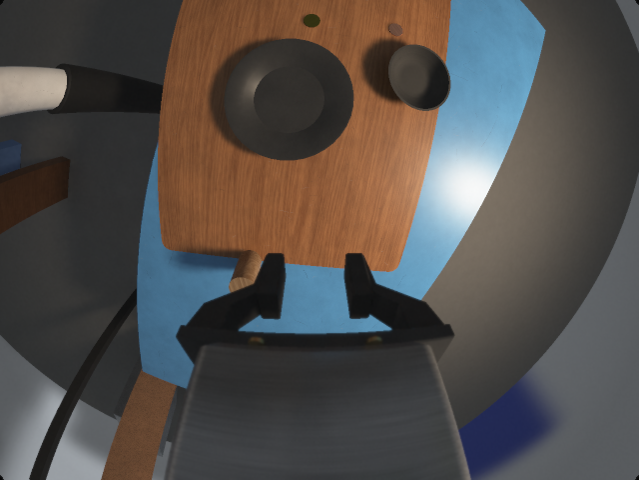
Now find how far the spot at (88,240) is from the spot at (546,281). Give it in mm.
around 3736 mm
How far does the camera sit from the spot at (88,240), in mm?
around 1067 mm
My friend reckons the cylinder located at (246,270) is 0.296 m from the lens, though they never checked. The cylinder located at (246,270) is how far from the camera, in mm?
around 308 mm
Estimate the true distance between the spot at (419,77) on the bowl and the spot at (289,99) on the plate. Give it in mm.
around 184 mm
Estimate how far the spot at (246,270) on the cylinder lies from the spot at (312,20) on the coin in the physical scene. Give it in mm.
around 343 mm
